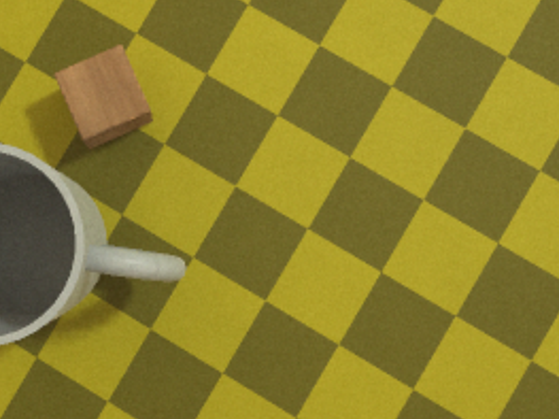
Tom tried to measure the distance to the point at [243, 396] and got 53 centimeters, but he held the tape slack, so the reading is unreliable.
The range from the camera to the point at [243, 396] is 39 centimeters.
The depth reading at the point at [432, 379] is 40 centimeters.
